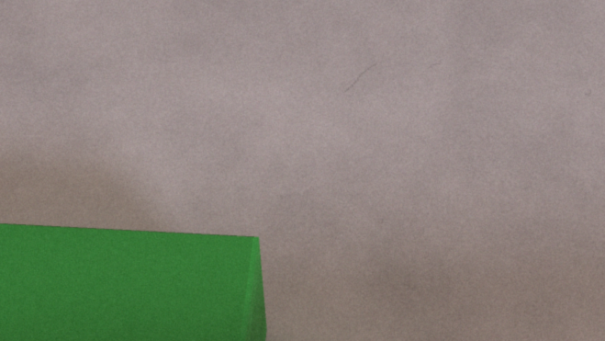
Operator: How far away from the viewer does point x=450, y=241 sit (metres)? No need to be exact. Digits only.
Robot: 0.39
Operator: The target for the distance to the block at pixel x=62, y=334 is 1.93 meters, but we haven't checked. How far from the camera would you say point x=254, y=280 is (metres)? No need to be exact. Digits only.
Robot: 0.34
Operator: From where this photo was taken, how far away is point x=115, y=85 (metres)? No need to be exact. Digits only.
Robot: 0.43
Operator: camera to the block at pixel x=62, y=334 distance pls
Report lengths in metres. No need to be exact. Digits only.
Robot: 0.33
